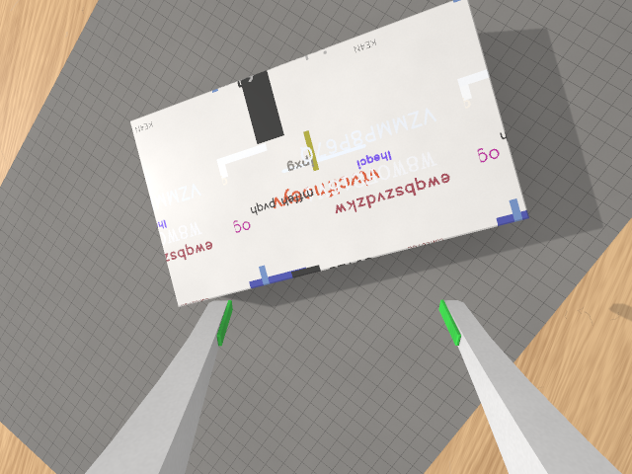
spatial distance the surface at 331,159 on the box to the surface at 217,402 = 196mm
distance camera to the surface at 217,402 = 278mm
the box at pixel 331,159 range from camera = 212mm
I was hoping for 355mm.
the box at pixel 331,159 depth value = 212mm
